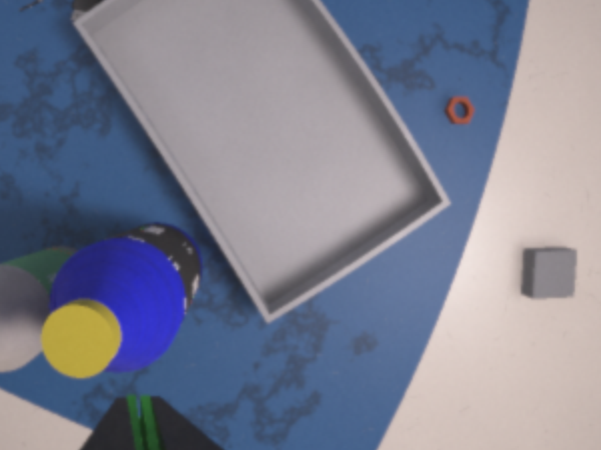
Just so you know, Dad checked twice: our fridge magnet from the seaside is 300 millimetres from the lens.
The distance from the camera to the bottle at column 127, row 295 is 247 millimetres.
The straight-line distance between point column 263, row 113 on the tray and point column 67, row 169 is 154 millimetres.
